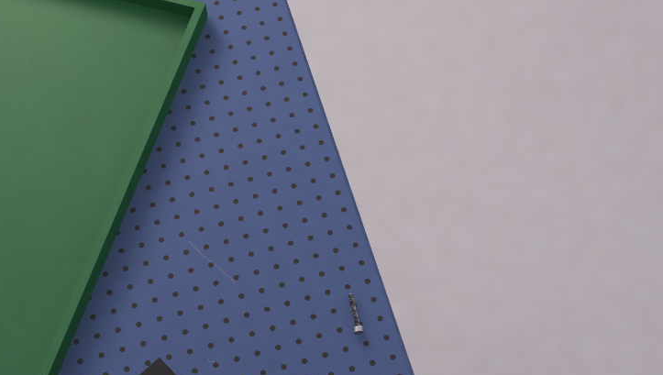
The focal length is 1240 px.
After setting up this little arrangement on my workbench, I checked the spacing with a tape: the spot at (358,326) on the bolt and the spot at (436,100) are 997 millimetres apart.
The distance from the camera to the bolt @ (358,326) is 664 millimetres.
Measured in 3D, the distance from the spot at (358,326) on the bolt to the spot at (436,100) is 997 millimetres.
